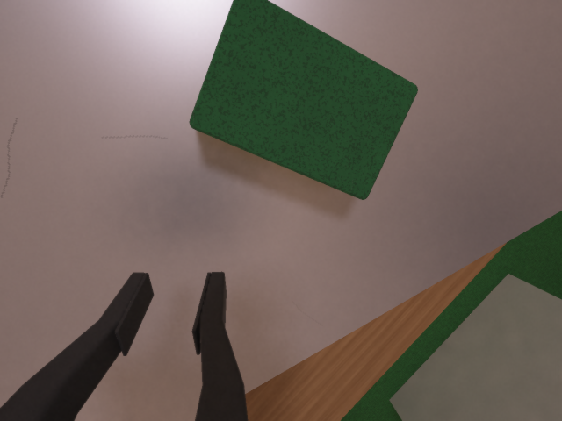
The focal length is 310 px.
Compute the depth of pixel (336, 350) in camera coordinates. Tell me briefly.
The depth is 22 centimetres.
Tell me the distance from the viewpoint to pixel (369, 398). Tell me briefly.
It's 142.2 centimetres away.
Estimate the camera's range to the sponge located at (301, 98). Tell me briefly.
Roughly 13.8 centimetres from the viewpoint.
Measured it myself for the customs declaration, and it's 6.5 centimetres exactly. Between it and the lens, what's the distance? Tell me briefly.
The camera is 6.5 centimetres from the sponge located at (301, 98).
